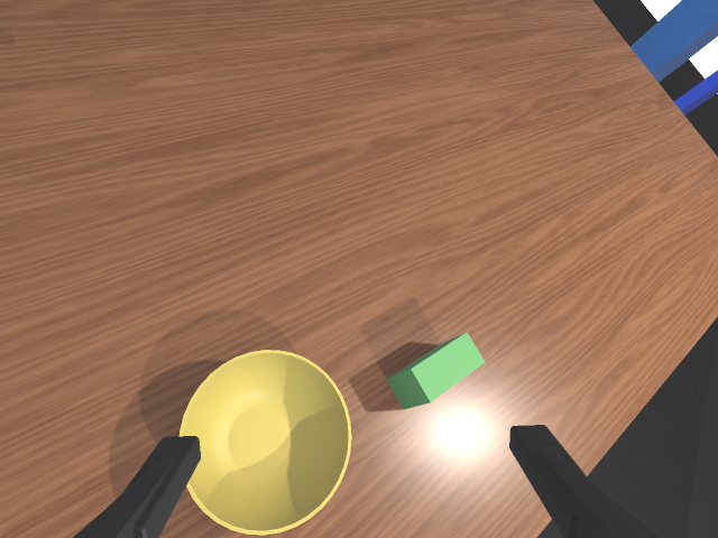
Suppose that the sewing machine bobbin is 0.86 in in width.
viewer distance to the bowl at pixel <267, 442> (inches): 17
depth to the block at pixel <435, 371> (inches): 18
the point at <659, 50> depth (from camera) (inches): 73
